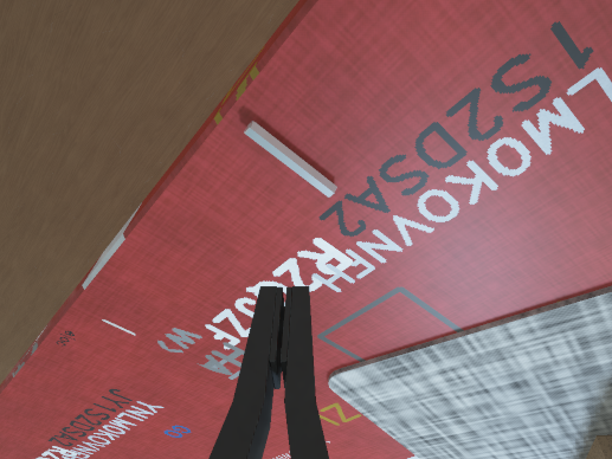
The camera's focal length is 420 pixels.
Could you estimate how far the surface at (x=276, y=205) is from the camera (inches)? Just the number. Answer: 6.5
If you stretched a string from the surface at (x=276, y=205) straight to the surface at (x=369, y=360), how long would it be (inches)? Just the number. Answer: 4.5
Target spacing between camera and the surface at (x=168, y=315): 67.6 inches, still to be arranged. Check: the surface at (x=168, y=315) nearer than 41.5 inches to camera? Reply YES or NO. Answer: YES.
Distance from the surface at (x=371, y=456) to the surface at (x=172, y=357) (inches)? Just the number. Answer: 7
